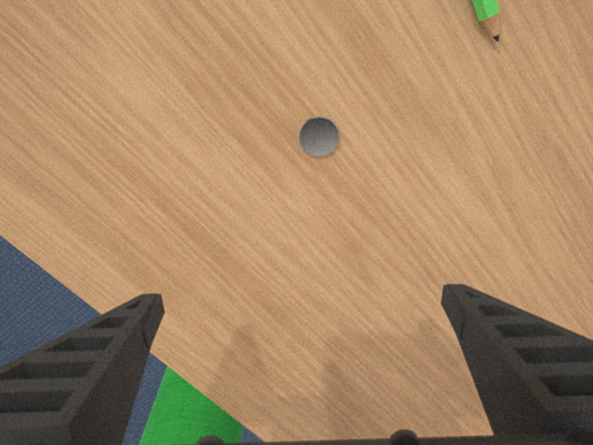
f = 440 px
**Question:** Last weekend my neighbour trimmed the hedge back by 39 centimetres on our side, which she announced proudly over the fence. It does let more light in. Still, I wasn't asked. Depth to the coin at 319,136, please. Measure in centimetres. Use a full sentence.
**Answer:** The camera is separated from the coin at 319,136 by 19.6 centimetres.

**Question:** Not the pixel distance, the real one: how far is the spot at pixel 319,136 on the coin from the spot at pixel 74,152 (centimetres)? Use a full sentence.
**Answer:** A string stretched from the spot at pixel 319,136 on the coin to the spot at pixel 74,152 would measure 11.3 centimetres.

